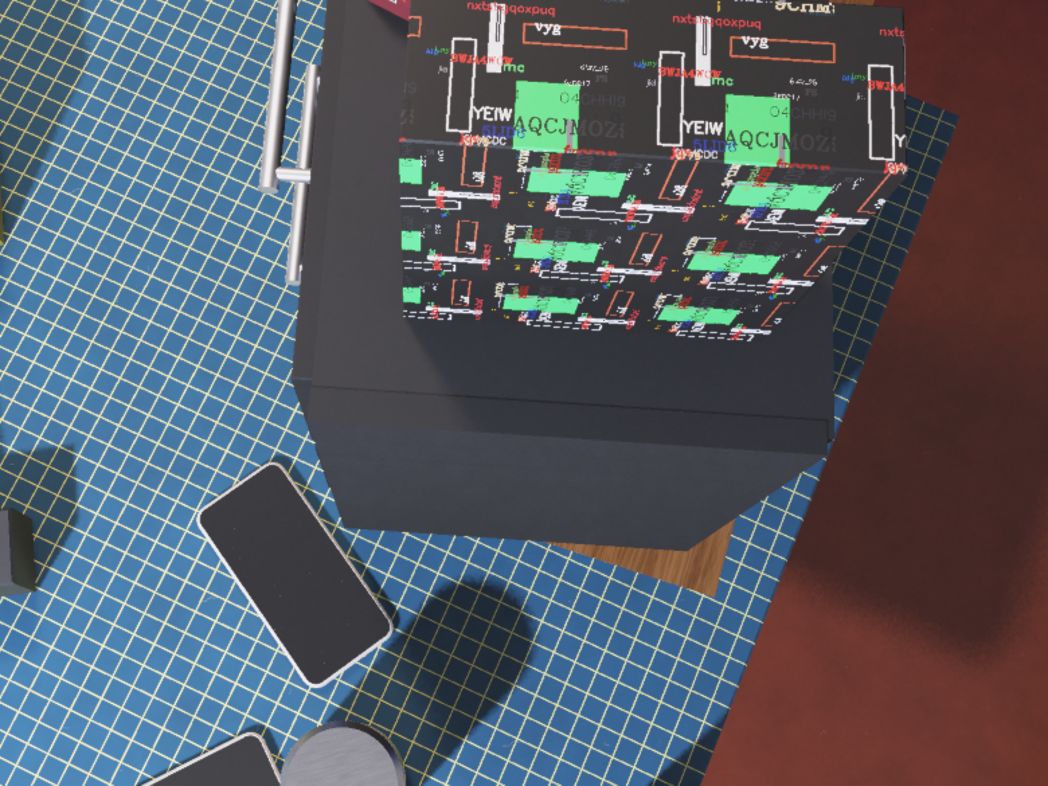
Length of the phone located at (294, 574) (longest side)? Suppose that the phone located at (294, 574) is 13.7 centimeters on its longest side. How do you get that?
Actual size = 13.7 cm (given)
There's nothing to calculate: the length is 13.7 cm.
